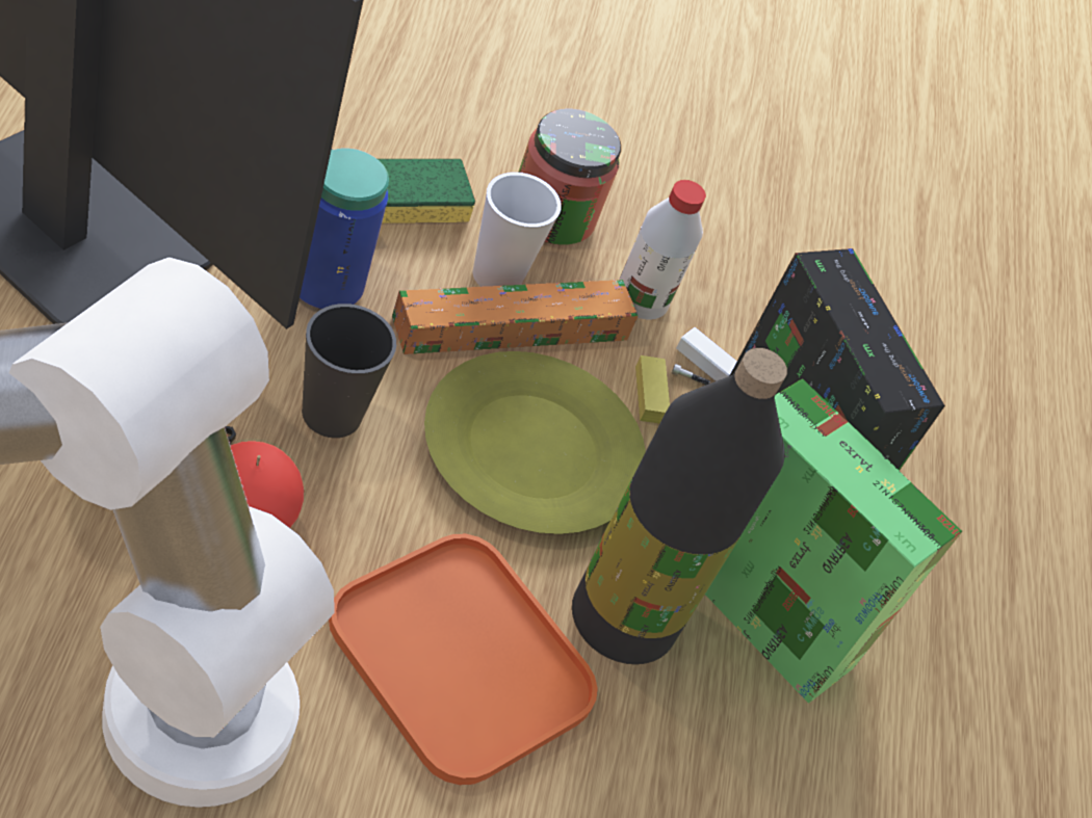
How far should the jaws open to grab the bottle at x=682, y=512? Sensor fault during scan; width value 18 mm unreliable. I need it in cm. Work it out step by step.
Distance ≈ 115.2 cm
Endpoints: (634, 476), (743, 532)
Size in pixels = √((743 − 634)² + (532 − 476)²) = 123 px
Focal length ≈ 1640 px
True size = distance × size in pixels / focal length = 115.2 × 123 / 1640 = 8.6 cm
